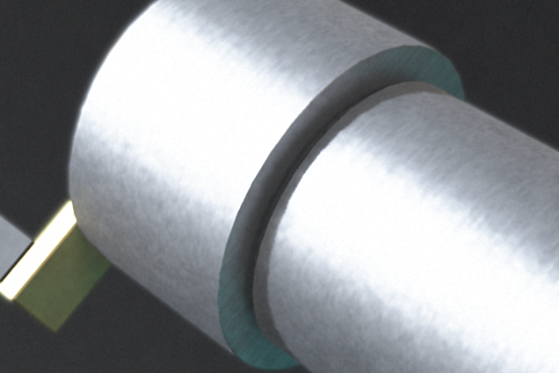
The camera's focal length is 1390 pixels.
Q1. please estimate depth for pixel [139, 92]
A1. 29.7cm.

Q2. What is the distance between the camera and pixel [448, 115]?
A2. 28.6cm.

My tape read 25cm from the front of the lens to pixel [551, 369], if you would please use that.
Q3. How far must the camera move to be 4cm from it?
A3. 21cm.

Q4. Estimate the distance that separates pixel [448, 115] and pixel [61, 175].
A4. 147.8cm.

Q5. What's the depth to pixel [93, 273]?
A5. 34cm.

